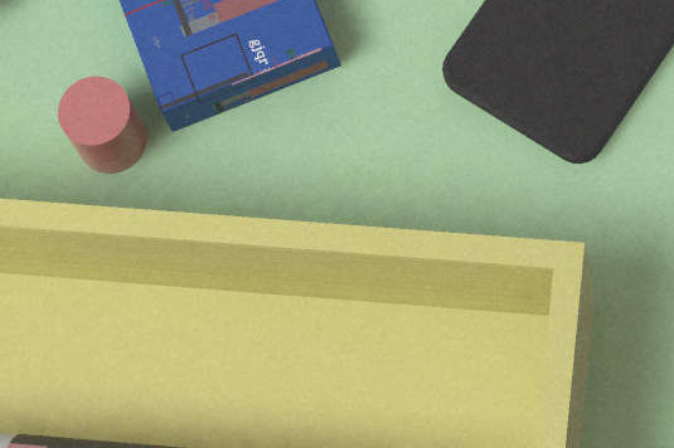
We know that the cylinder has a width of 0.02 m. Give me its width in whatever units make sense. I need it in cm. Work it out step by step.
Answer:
Physical size ≈ 2.0 cm (as stated)
There's nothing to calculate: the width is 2.0 cm.
